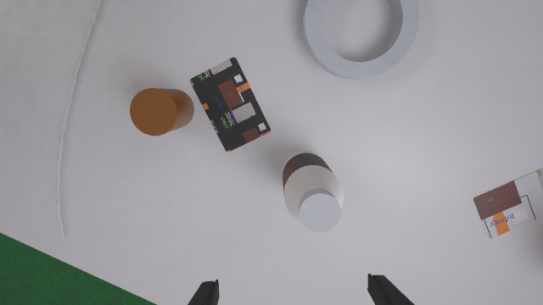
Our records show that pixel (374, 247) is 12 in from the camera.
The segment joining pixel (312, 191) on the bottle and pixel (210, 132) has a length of 5 in.
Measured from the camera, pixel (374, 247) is 12 in away.
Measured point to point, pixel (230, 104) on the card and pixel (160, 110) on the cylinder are 3 in apart.
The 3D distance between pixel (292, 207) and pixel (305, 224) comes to 1 in.
